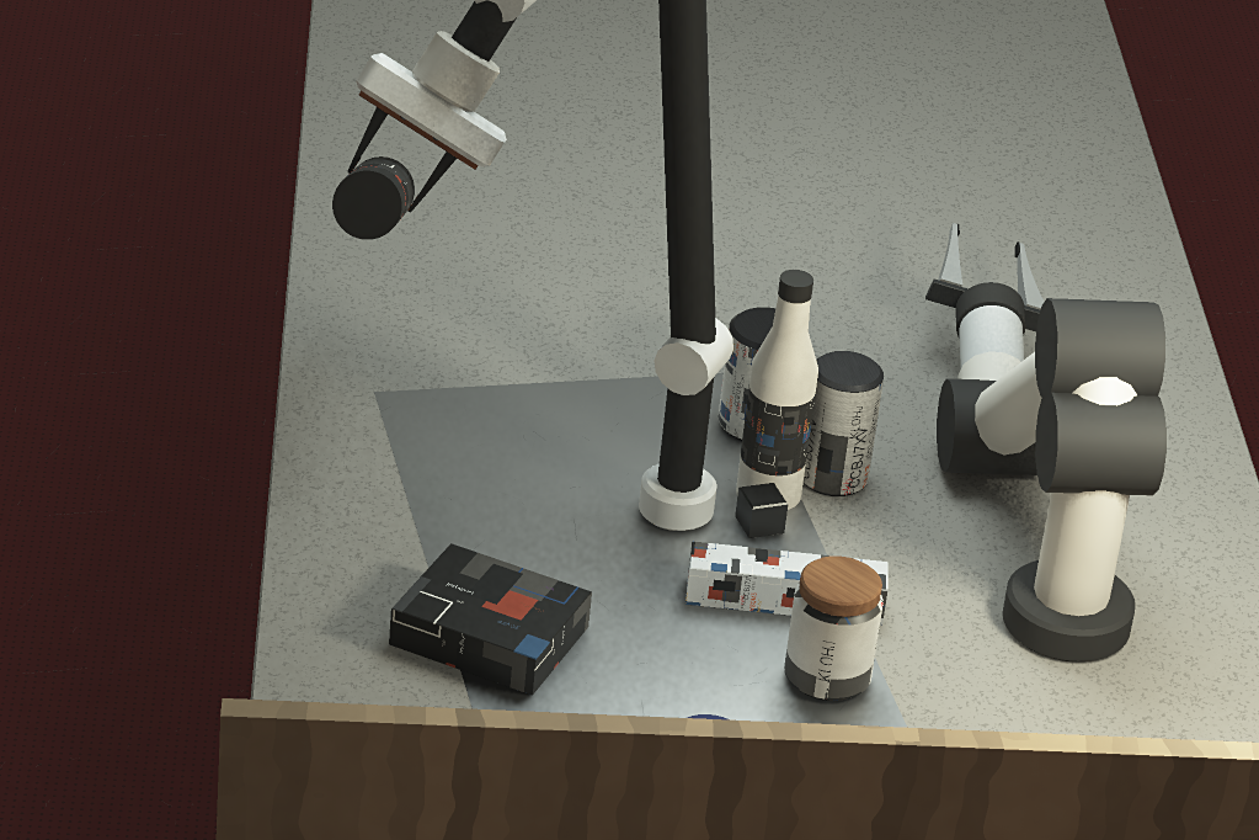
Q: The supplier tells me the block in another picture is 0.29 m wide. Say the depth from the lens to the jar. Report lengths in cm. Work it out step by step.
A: Physical size ≈ 7.4 cm
Edge pixels: (790, 622), (878, 634)
Size in pixels = √((878 - 790)² + (634 - 622)²) = 89 px
Focal length ≈ 3580 px
Depth = focal length × physical size / size in pixels = 3580 × 7.4 / 89 = 297.7 cm
